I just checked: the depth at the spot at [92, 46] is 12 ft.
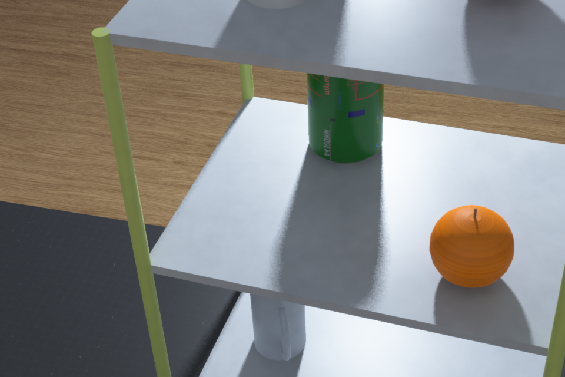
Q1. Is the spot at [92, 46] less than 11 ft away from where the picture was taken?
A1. no

